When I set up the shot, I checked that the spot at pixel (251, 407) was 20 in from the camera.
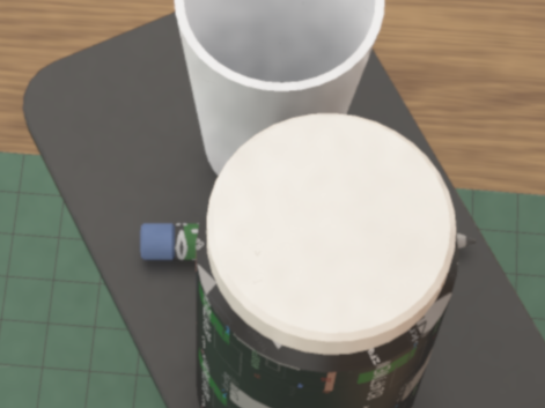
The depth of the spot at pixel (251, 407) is 20 in.
